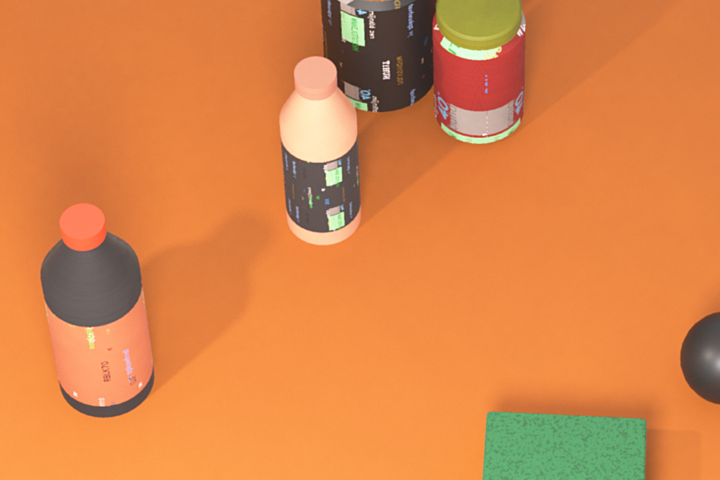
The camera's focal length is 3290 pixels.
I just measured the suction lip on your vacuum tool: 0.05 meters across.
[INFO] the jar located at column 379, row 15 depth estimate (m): 2.42
